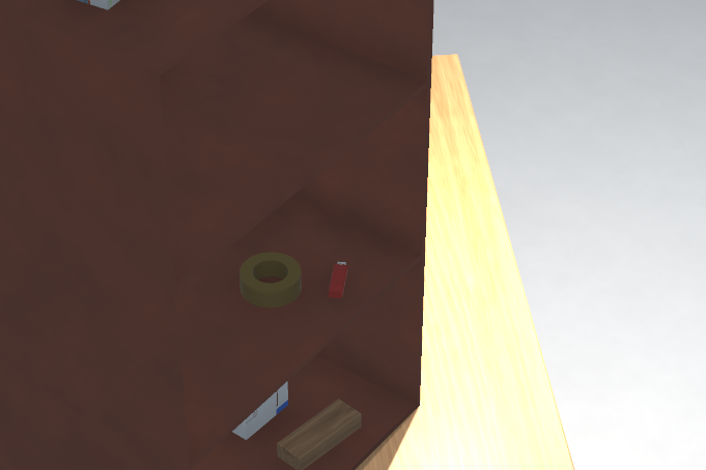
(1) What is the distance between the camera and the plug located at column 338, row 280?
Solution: 1.65 m or so.
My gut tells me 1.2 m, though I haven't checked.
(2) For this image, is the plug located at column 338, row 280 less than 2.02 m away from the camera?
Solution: Yes.
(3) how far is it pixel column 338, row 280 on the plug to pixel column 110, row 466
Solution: That's roughly 0.27 m.
